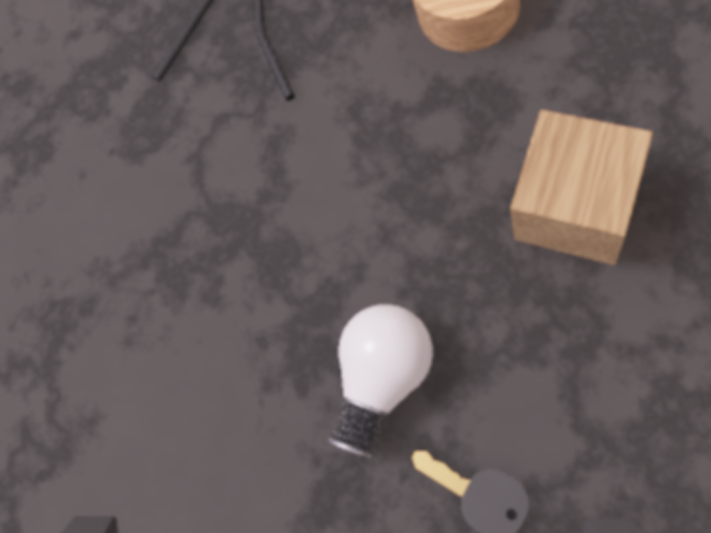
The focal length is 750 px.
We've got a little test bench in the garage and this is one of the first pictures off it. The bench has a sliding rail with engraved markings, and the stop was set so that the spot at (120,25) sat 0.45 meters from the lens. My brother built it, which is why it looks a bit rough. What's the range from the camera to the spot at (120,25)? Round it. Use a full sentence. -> The spot at (120,25) sits 0.45 meters from the camera.
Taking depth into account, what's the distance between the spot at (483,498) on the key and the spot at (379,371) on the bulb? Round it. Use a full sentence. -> The vector from the spot at (483,498) on the key to the spot at (379,371) on the bulb has a length of 0.07 meters.
